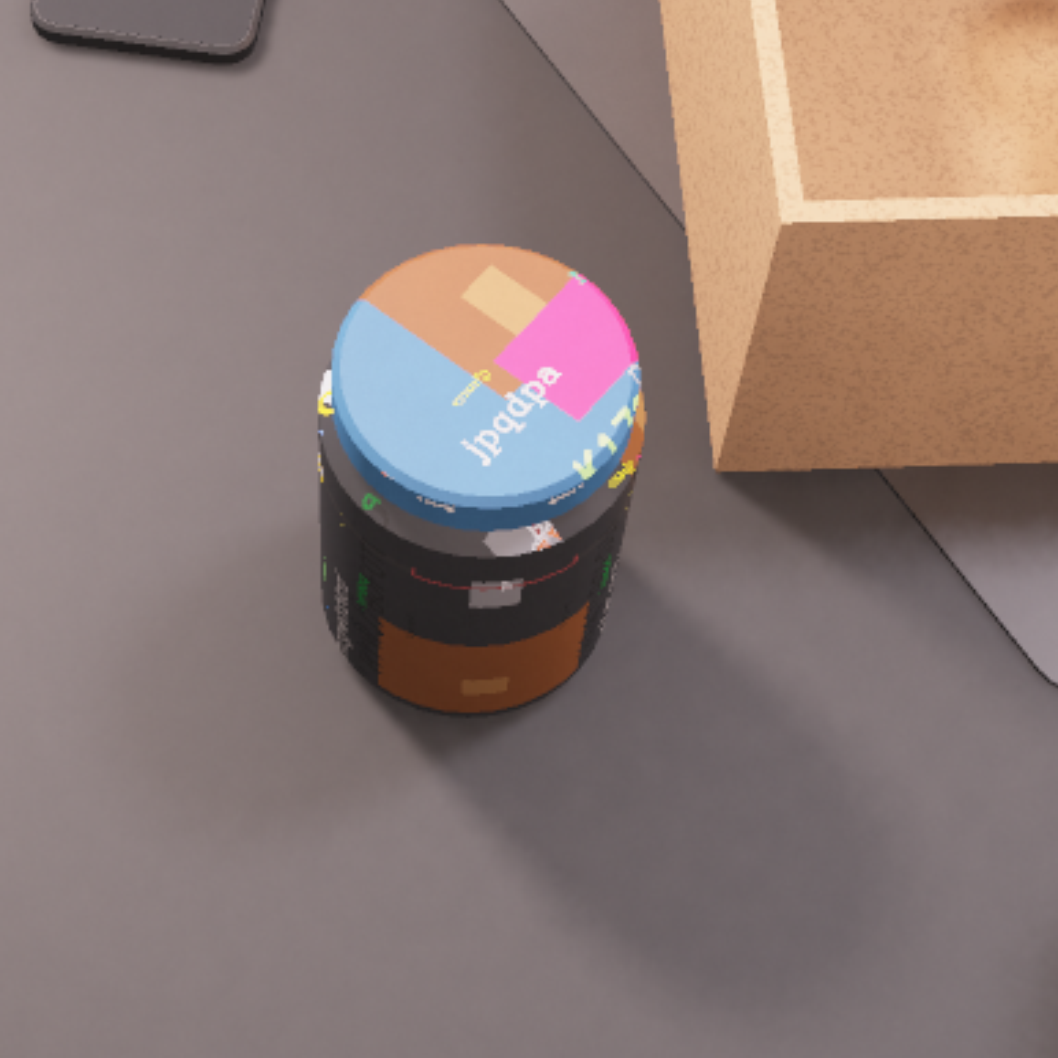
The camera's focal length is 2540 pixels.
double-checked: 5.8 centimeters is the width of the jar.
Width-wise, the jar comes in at 5.8 centimeters.
